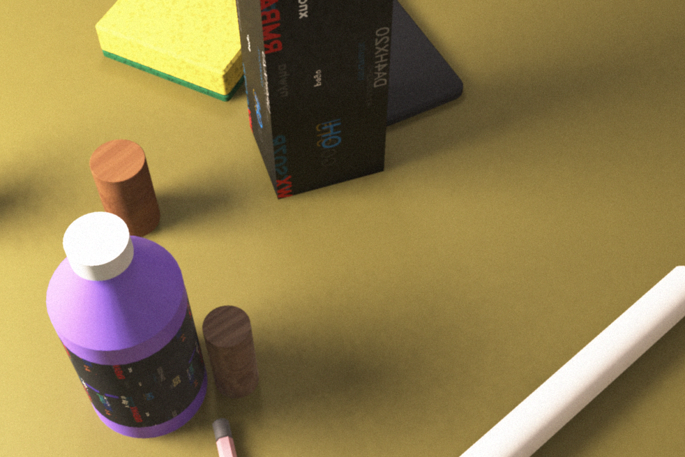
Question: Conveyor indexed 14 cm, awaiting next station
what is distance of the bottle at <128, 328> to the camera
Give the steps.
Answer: True span: about 6.6 cm
Edges: (67, 352), (187, 295)
Apparent span = sqrt((187 - 67)^2 + (352 - 295)^2) = 133 px
Focal length: about 980 px
Depth = focal length * true span / apparent span = 980 * 6.6 / 133 = 48.6 cm
